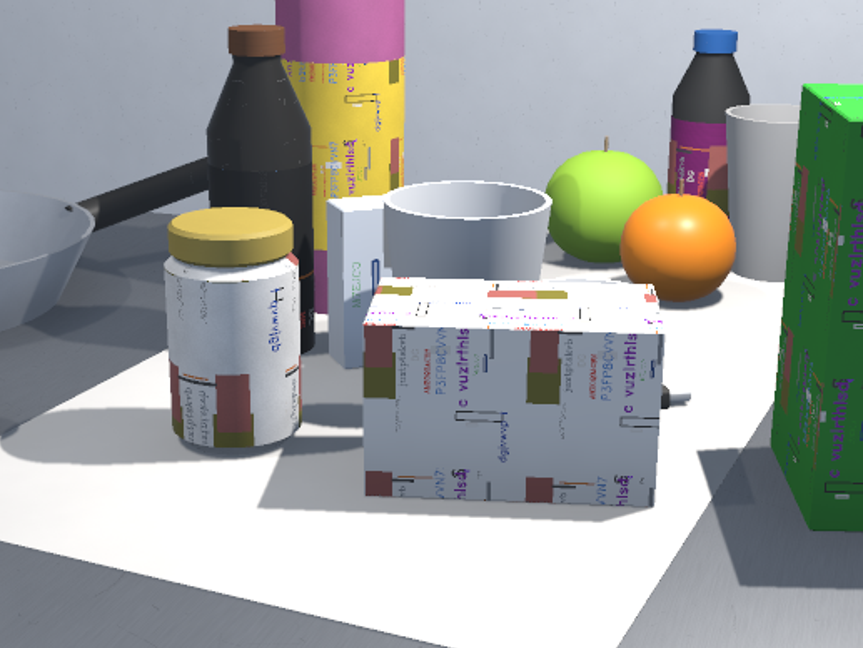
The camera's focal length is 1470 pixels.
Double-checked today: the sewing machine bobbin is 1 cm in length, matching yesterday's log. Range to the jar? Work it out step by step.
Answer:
Real size ≈ 11.3 cm
Endpoints: (228, 207), (238, 452)
Size in the image = √((238 - 228)² + (452 - 207)²) = 245 px
Depth = focal length × real size / size in the image = 1470 × 11.3 / 245 = 67.8 cm
